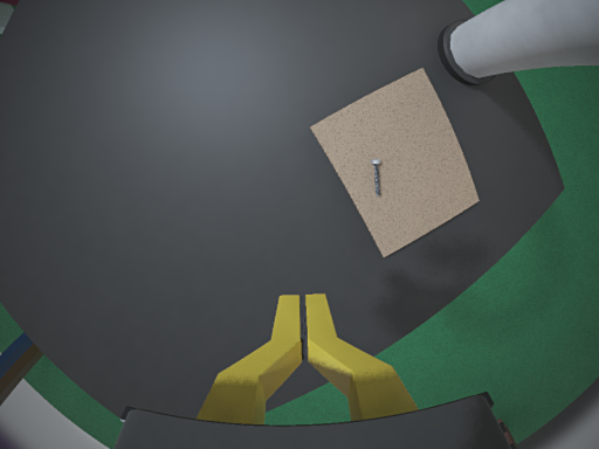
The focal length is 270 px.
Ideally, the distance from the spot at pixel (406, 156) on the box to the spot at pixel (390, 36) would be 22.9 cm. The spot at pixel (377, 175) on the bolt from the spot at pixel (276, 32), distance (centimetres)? 21
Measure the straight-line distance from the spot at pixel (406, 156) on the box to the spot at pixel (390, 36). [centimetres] 15.3
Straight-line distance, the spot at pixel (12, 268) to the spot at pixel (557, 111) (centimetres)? 207.9
